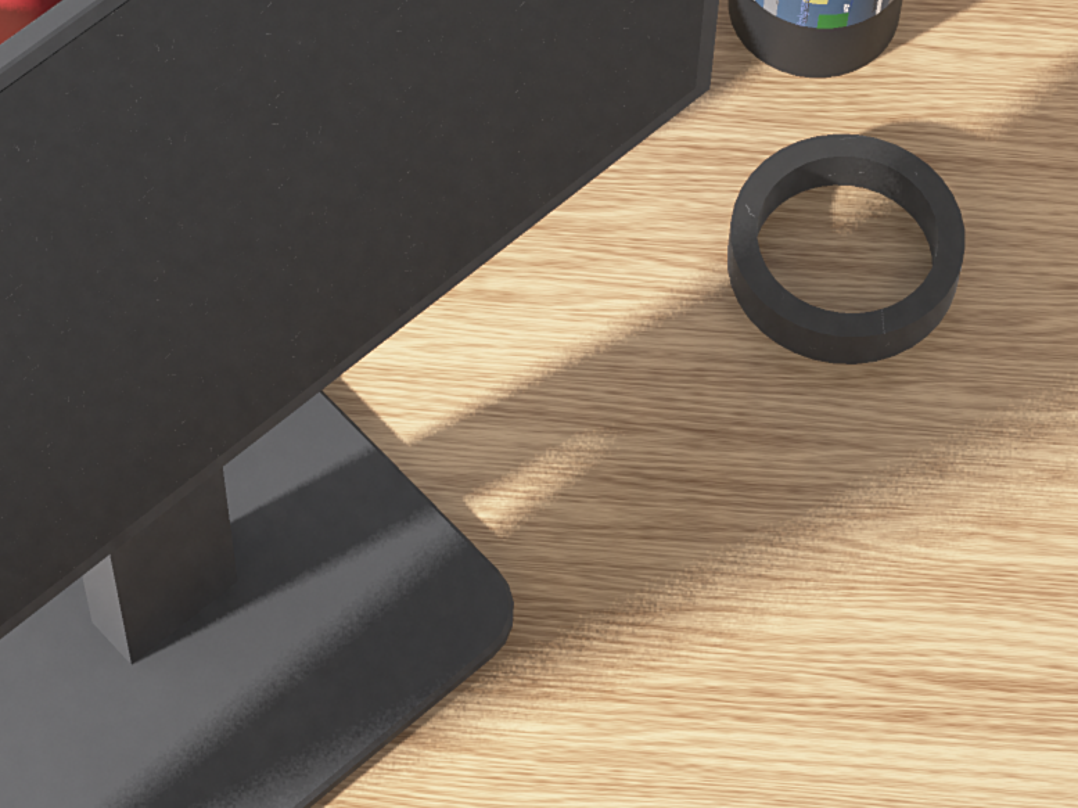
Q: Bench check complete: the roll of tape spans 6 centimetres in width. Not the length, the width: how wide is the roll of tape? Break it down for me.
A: Physical size ≈ 6.0 cm (from the question)
There's nothing to calculate: the width is 6.0 cm.
